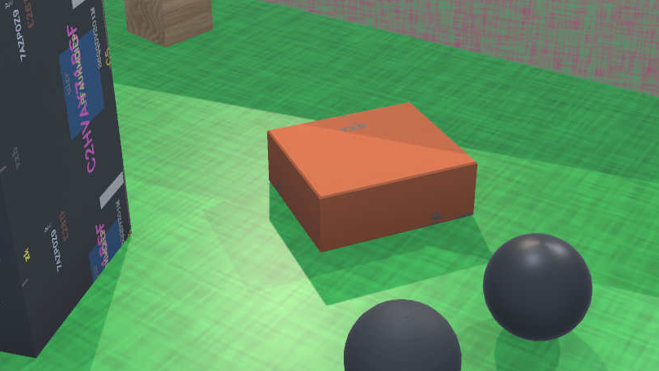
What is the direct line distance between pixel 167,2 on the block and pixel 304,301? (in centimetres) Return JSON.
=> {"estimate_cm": 29.6}
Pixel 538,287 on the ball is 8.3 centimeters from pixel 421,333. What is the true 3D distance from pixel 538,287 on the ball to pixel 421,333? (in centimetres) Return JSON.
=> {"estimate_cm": 8.3}
